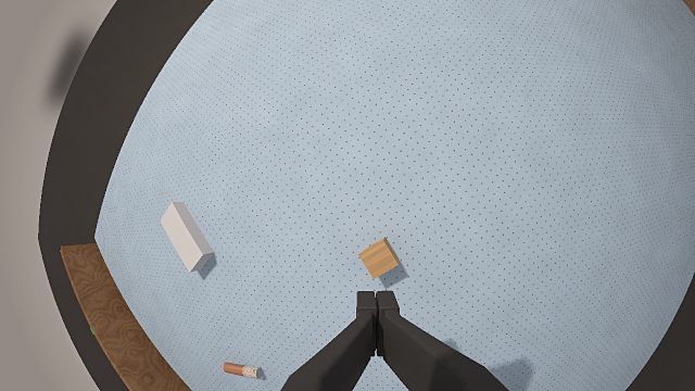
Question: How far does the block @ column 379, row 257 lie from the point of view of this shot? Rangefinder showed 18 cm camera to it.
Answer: 18 cm.

